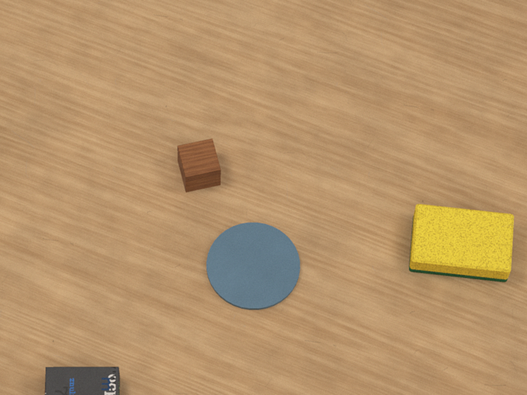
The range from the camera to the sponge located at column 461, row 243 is 176cm.
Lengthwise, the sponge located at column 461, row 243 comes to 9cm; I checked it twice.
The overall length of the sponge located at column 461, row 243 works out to 9cm.
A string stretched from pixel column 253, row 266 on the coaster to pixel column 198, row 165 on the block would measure 10cm.
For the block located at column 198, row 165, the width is 4cm.
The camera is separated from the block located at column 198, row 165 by 172cm.
